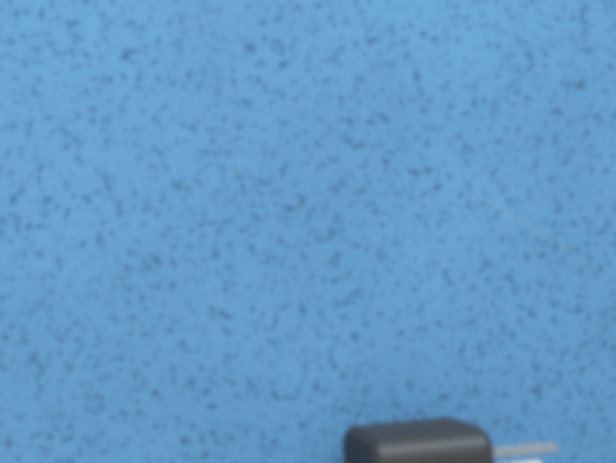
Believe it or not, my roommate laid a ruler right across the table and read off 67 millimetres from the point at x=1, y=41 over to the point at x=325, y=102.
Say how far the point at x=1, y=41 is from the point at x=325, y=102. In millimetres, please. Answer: 67 millimetres
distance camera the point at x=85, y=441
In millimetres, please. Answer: 314 millimetres
